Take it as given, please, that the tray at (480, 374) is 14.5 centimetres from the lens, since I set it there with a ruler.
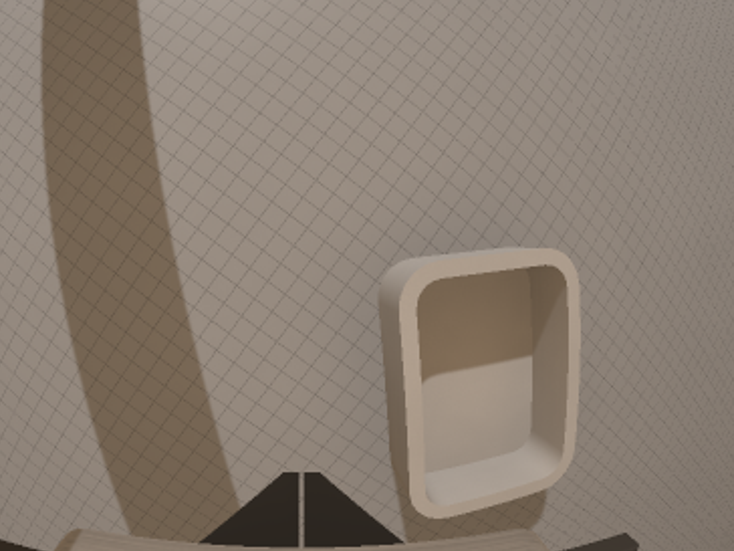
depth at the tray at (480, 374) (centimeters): 14.5
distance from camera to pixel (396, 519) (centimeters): 14.6
